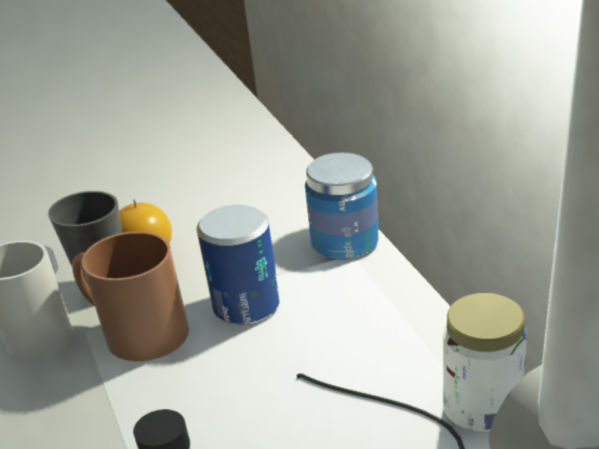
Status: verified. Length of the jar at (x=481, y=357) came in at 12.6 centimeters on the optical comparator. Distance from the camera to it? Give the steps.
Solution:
True span = 12.6 cm, as given
Endpoints: (485, 293), (485, 431)
Span in the image = 431 - 293 = 138 px
Focal length ≈ 900 px
Distance from the camera = focal length × true span / span in the image = 900 × 12.6 / 138 = 82.2 cm
